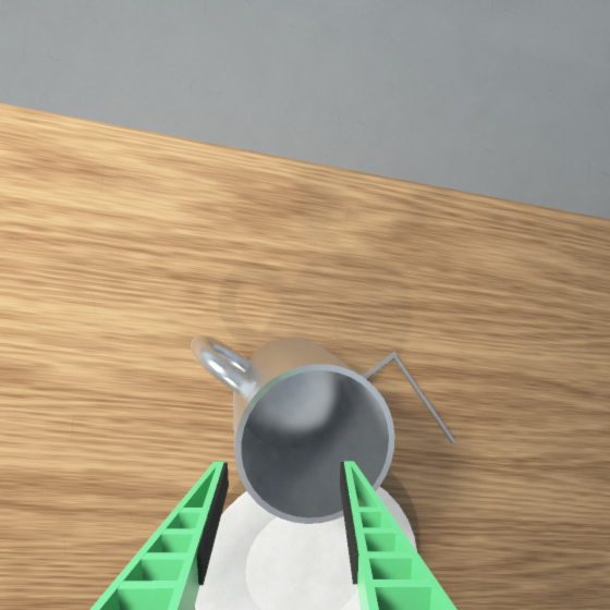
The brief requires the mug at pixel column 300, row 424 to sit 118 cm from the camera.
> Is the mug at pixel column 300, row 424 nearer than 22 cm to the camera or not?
no
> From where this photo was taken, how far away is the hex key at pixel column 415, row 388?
The depth is 30.8 cm.
